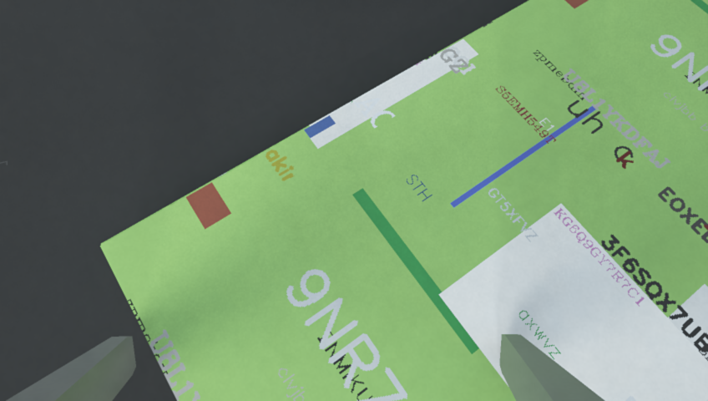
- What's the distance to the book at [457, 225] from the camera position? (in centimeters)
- Estimated at 11.3 cm.
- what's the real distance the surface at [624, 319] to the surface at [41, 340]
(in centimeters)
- Roughly 15.2 cm.
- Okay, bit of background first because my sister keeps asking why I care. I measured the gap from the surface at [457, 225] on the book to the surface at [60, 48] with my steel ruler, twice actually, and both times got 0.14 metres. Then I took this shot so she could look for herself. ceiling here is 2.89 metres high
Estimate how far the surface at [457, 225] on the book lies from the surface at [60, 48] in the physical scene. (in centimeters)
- I get 14 cm.
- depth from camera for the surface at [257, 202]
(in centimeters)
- The depth is 10.6 cm.
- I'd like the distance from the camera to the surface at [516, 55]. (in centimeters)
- 12.7 cm from the camera.
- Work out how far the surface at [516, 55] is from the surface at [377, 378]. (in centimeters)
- Straight line: 10 cm.
